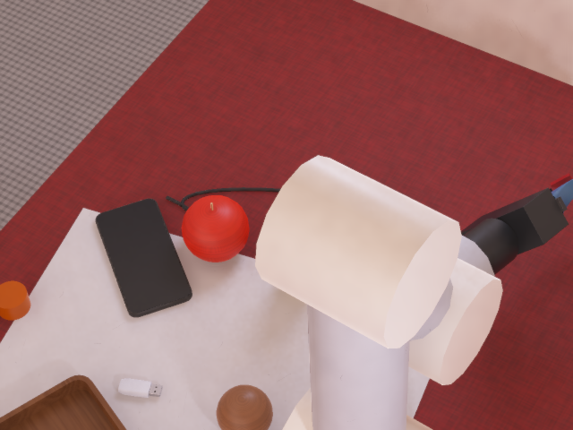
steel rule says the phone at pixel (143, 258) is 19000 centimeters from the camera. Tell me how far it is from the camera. I think there's been a mix-up: it looks like 167.7 centimeters, not 19000 centimeters.
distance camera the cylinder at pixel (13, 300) ~163.5 centimeters
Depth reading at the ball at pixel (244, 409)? ~149.6 centimeters
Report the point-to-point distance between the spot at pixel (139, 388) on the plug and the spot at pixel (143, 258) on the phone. ~16.7 centimeters
